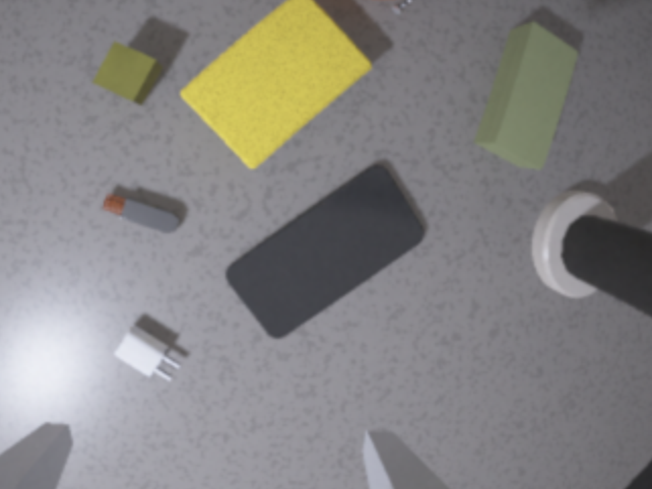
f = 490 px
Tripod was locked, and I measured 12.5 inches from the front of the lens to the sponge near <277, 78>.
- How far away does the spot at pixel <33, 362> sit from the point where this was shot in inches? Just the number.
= 13.9
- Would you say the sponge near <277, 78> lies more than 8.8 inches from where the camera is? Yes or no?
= yes
